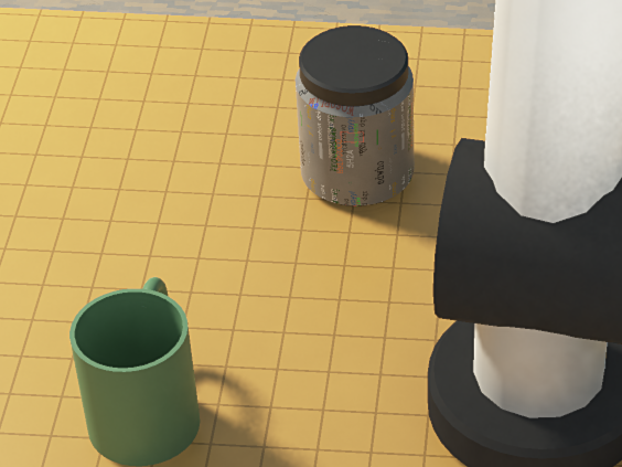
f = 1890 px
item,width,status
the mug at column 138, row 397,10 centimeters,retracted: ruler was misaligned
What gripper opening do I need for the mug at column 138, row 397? about 6.9 centimeters
